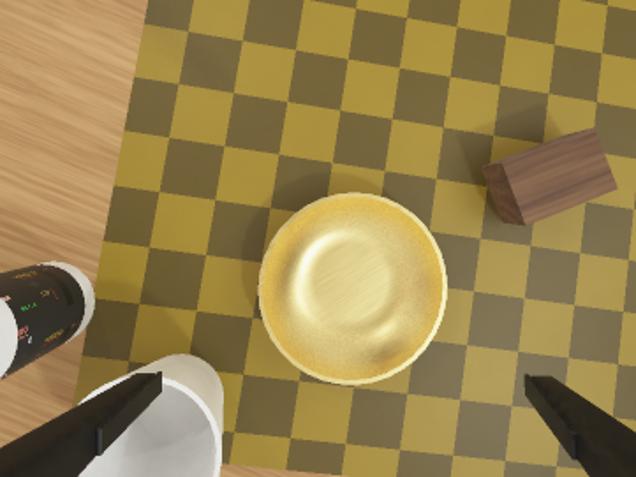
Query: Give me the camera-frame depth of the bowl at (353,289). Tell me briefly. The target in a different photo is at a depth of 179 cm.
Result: About 36.6 cm.
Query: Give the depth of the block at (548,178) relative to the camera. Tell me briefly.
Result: Depth: 32.1 cm.
